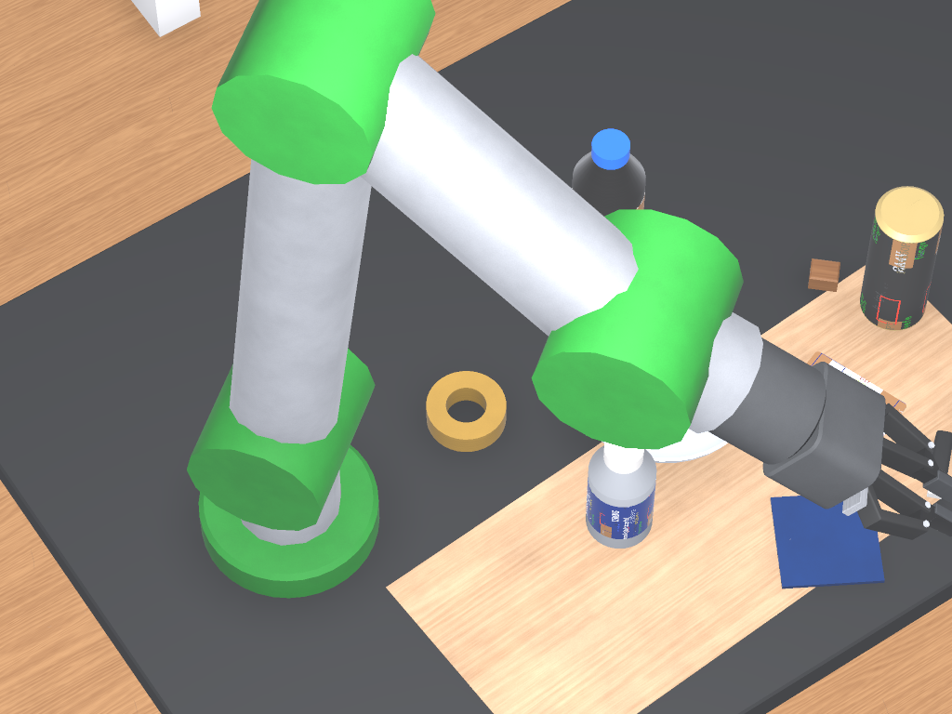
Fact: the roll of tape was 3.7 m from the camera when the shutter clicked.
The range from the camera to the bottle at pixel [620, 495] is 3.56 m.
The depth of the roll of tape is 3.7 m.
